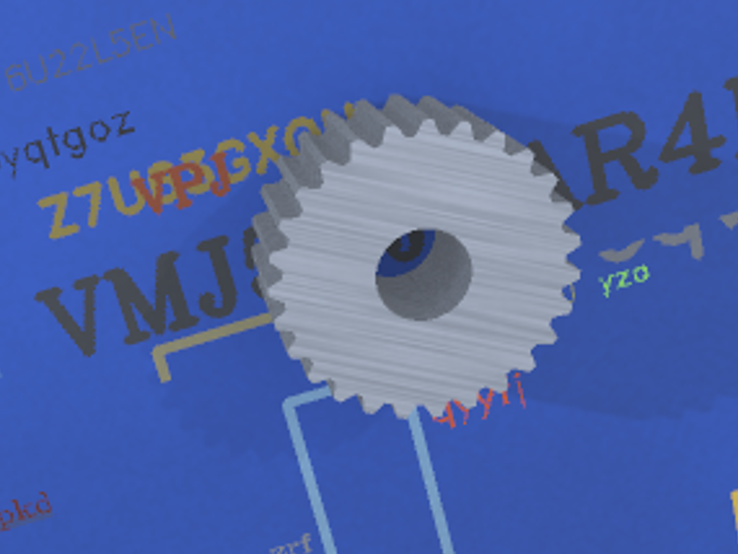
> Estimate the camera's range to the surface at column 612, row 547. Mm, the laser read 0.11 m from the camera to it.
0.11 m
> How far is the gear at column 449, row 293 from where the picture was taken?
0.09 m
